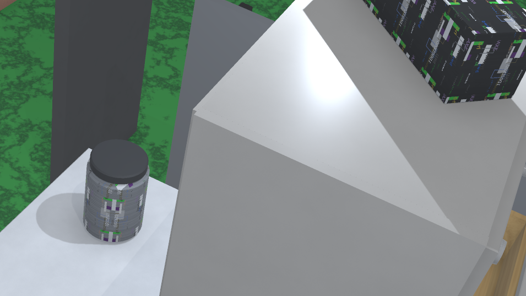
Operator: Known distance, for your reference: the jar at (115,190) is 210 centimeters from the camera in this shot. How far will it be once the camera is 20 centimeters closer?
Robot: 190 centimeters
